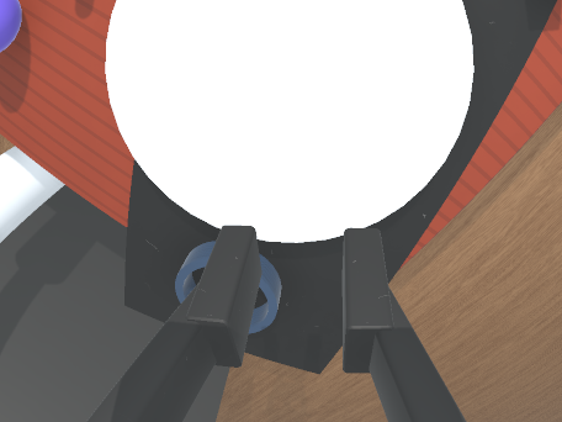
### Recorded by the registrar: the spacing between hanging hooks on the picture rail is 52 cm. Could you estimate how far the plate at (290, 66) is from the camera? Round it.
Roughly 21 cm from the viewpoint.

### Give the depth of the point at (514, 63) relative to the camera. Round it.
18 cm from the camera.

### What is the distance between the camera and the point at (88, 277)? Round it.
It's roughly 58 cm from the lens.

